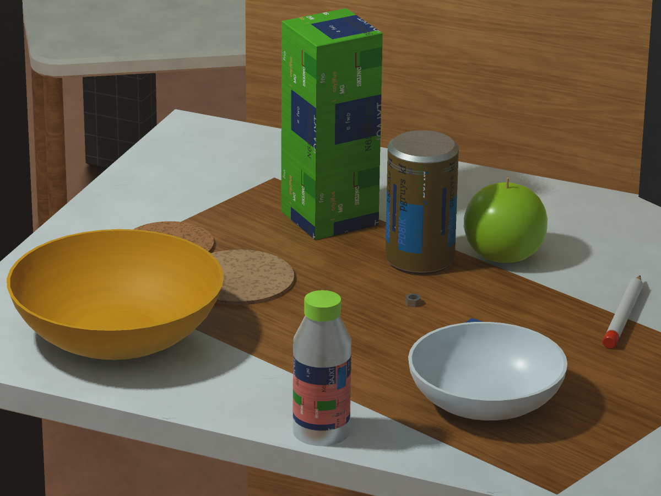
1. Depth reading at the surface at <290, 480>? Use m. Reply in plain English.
About 3.22 m from the camera.
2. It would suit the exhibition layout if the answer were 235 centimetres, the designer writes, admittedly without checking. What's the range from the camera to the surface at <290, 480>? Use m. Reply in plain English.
Around 3.22 m.
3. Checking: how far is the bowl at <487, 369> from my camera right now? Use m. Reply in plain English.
2.3 m or so.
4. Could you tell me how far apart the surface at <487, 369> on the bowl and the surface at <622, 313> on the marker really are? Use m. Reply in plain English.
Roughly 0.16 m.
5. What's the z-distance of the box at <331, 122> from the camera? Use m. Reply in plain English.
2.48 m from the camera.
